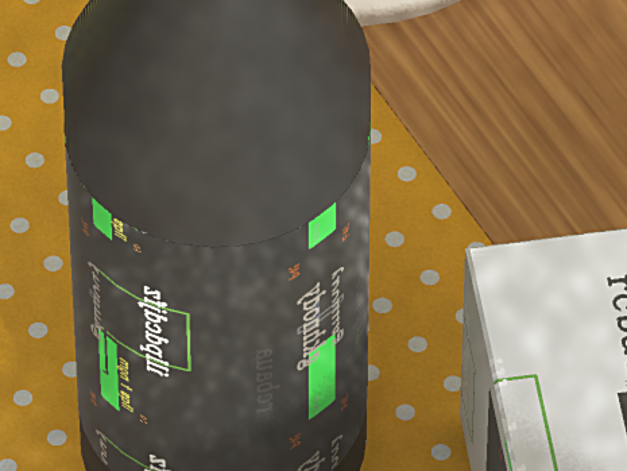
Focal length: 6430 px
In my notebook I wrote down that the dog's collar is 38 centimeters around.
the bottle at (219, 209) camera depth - 119 centimeters
